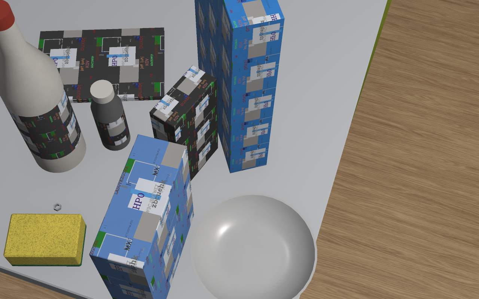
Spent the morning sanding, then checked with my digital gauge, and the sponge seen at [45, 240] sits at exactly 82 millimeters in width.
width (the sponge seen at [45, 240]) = 82 millimeters
